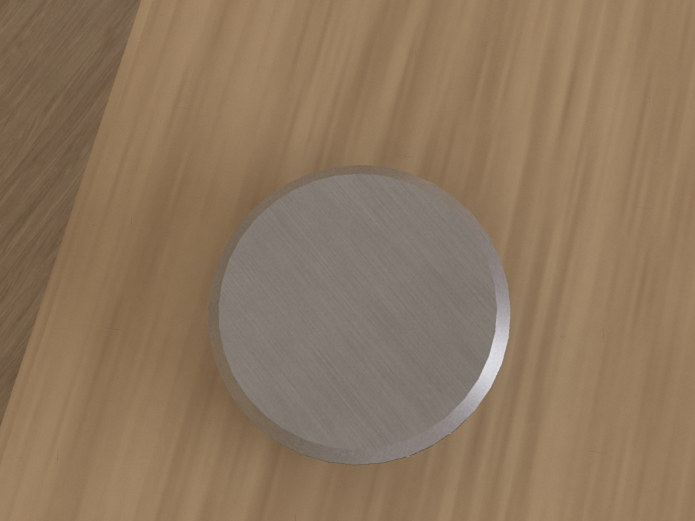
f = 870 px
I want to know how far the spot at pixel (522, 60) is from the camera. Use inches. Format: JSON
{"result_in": 11.4}
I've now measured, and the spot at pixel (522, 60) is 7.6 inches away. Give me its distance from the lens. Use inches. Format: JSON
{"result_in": 7.6}
